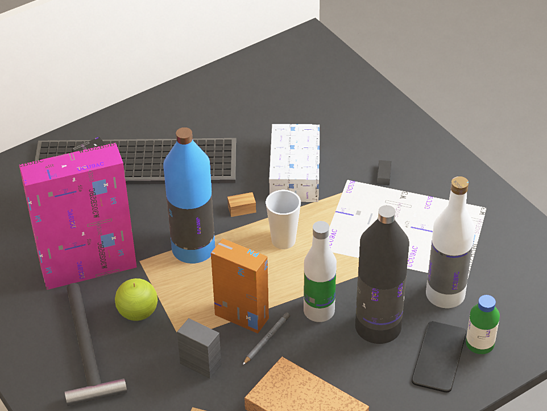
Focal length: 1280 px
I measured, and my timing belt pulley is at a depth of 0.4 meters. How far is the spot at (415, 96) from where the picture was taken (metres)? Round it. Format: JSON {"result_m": 4.3}
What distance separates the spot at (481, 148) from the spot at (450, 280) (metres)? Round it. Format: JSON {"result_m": 1.8}
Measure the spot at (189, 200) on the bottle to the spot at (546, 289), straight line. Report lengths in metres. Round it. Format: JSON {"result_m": 0.7}
